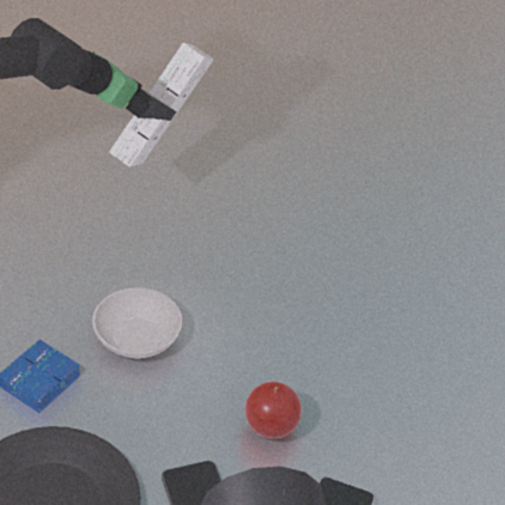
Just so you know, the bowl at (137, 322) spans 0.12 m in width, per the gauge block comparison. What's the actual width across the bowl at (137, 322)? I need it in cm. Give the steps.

Physical size ≈ 12.0 cm (given)
No estimate is needed, so the answer is 12.0 cm.
